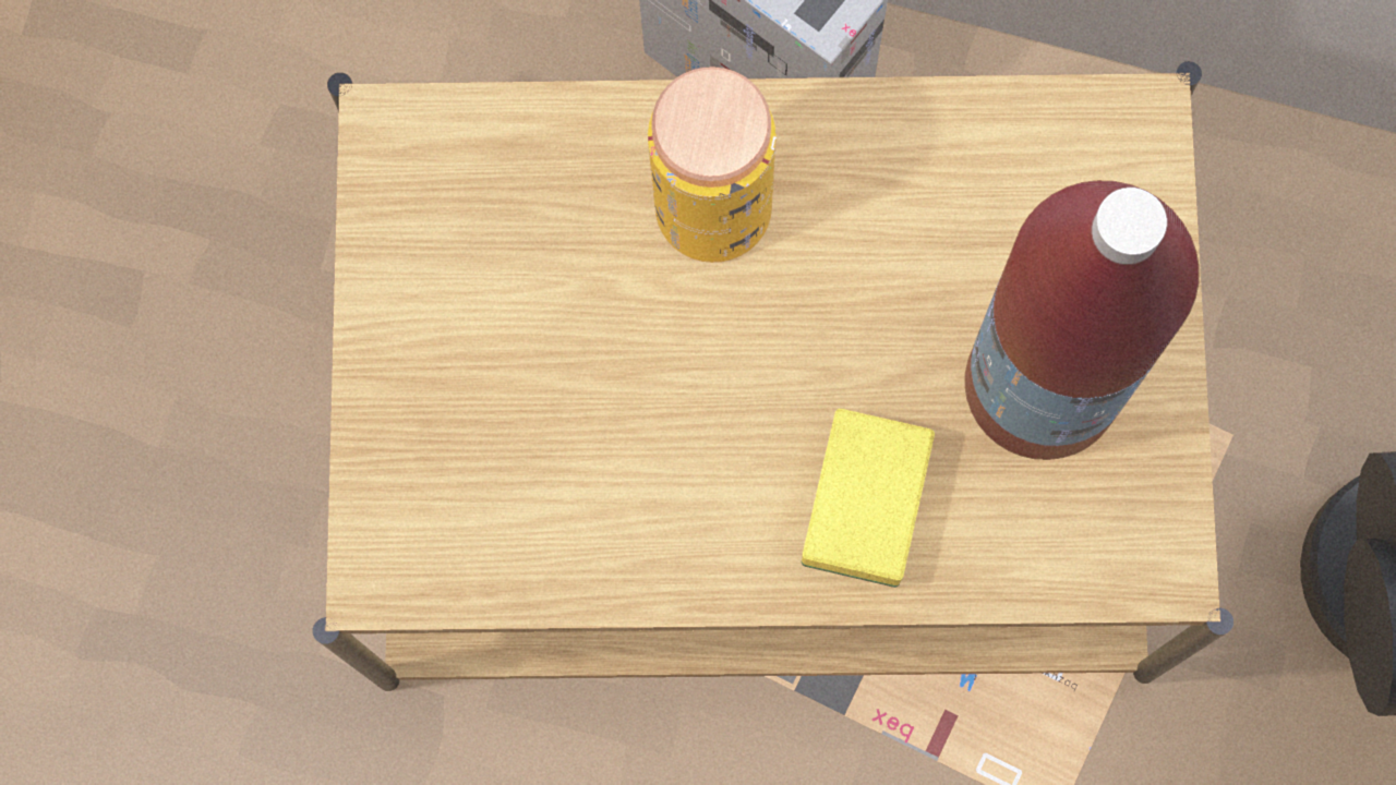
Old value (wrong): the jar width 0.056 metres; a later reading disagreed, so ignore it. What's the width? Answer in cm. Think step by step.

Depth ≈ 125.9 cm
Edge pixels: (650, 165), (773, 165)
Size in the image = 773 - 650 = 123 px
Focal length ≈ 2440 px
Real size = depth * size in the image / focal length = 125.9 * 123 / 2440 = 6.3 cm
